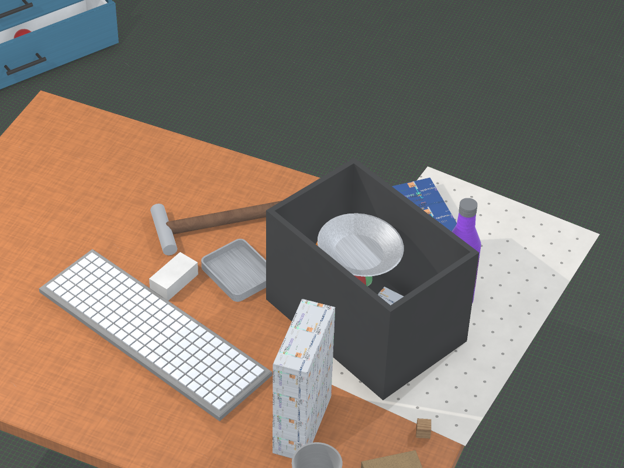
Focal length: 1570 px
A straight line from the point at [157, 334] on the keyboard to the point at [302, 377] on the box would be 1.3 ft long.
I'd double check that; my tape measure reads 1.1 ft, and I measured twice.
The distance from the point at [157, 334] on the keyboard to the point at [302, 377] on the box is 1.1 ft.
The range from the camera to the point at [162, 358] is 7.2 ft.
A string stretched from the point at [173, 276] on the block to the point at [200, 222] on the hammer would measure 0.4 ft.
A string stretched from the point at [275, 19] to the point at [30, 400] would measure 5.6 ft.
